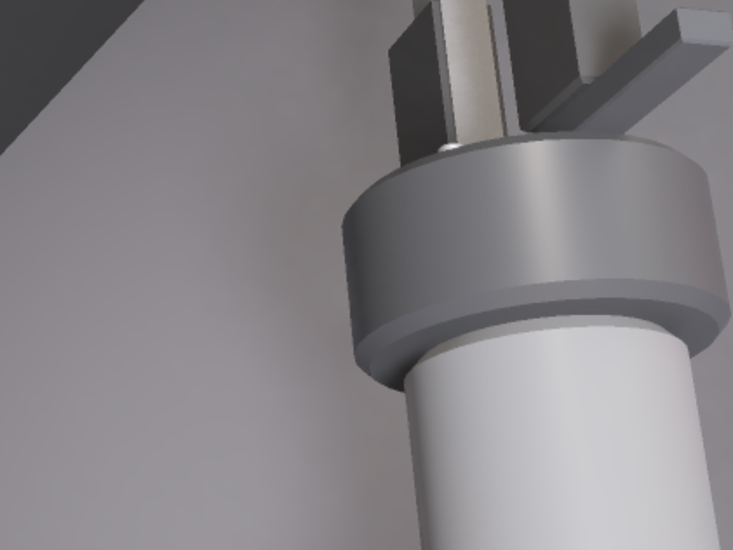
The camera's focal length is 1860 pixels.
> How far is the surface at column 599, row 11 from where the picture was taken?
312 mm
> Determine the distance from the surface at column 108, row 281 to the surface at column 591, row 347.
131 mm
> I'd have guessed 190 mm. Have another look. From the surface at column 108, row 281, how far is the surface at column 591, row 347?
131 mm
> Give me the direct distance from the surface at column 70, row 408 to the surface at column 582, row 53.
138 mm
